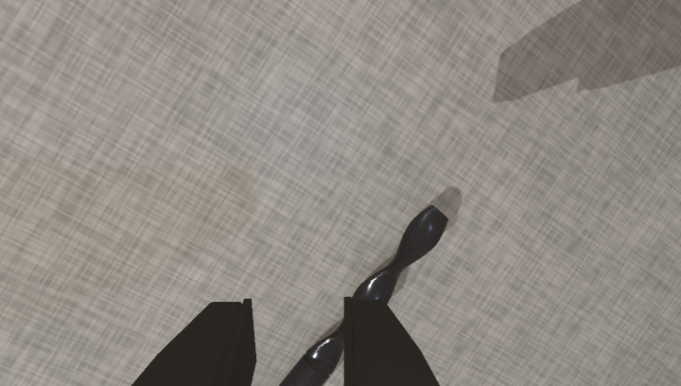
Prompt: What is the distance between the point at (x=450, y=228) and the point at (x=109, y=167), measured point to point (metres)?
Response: 0.128

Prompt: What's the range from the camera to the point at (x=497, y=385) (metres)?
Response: 0.246

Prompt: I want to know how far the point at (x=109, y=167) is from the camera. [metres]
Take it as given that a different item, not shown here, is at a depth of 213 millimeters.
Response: 0.189

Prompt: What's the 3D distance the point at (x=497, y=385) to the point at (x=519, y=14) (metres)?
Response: 0.156

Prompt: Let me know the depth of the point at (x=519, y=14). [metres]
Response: 0.21

